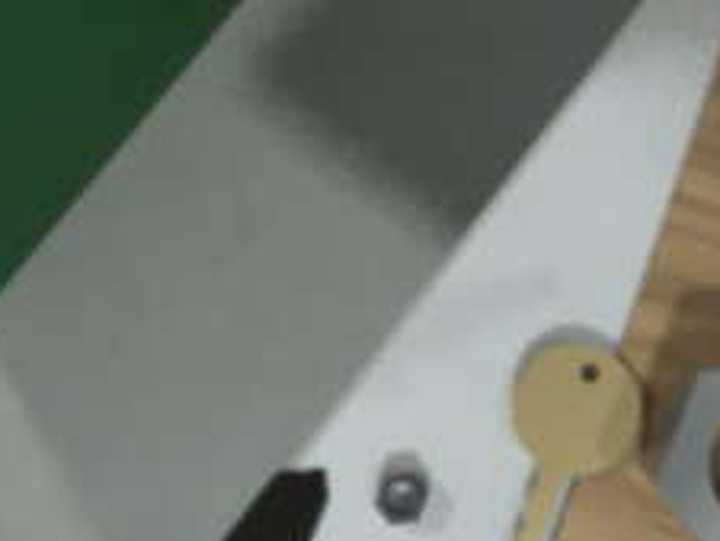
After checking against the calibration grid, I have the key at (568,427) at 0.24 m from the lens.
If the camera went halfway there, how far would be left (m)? 0.12 m
